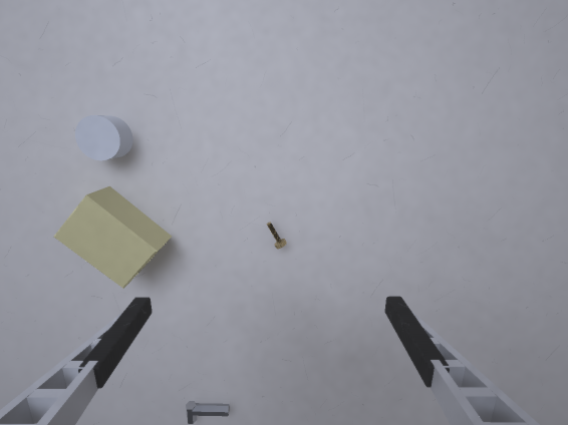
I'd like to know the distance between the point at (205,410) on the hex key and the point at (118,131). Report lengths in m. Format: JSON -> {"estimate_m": 0.254}
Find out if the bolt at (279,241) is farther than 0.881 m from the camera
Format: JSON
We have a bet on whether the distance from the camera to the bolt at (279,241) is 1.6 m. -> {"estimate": false}
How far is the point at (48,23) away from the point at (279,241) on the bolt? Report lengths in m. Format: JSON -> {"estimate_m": 0.216}
